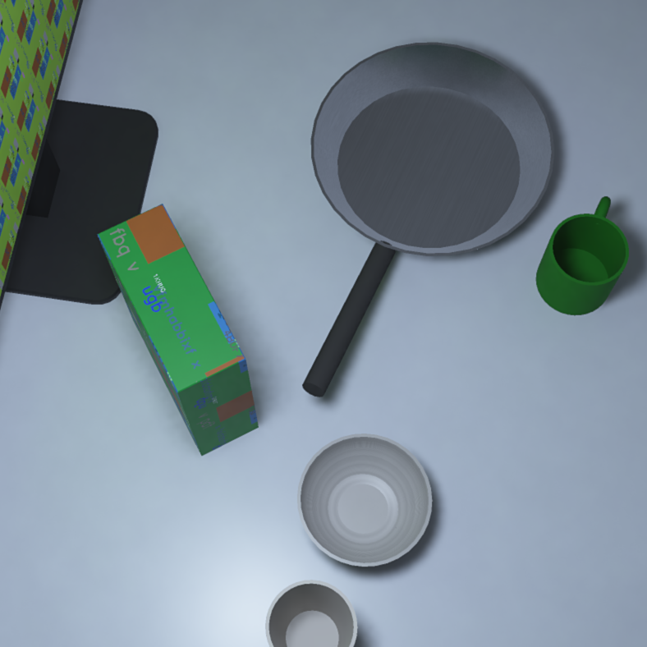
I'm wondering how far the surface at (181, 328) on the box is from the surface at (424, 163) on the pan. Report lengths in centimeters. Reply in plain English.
Just about 38.7 cm.
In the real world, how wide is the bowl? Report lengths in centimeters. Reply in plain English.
Around 12 cm, I'd say.
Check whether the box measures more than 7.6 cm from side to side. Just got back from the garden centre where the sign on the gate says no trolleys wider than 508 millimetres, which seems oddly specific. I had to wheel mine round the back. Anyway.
No.
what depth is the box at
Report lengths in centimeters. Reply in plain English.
The box sits about 96.3 cm away.
